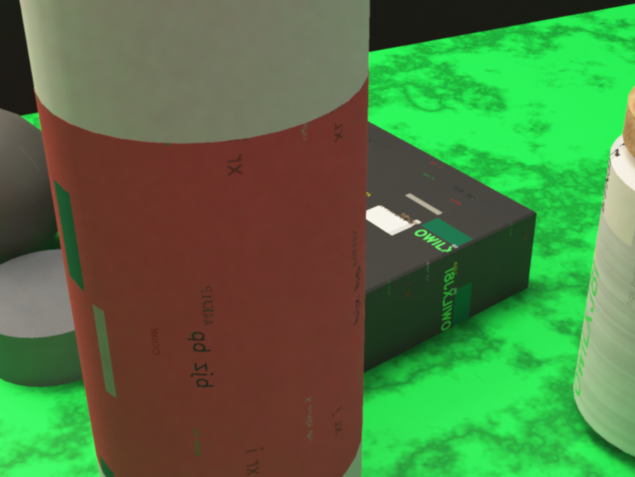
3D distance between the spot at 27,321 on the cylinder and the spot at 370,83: 28cm
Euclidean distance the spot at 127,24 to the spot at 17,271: 22.2cm
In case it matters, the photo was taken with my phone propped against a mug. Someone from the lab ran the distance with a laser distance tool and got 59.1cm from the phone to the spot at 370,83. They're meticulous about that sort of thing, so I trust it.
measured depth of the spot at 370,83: 59.1cm
